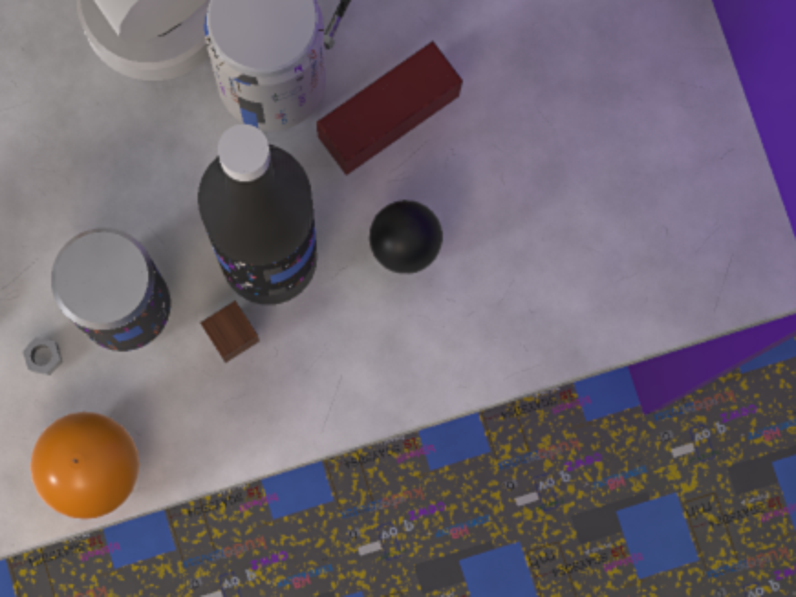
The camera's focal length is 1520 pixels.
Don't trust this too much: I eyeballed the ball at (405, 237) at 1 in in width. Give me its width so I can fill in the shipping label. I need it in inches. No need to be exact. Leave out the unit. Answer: 2
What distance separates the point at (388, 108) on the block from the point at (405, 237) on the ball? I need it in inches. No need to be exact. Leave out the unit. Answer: 4
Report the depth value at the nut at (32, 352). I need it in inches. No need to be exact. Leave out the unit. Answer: 46
